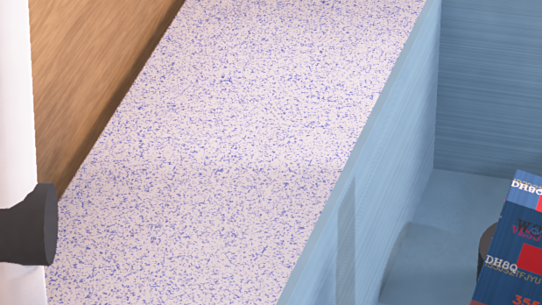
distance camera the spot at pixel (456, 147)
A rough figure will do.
1.4 m
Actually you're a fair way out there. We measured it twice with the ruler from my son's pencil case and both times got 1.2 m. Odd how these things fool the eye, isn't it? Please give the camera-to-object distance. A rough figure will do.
1.2 m
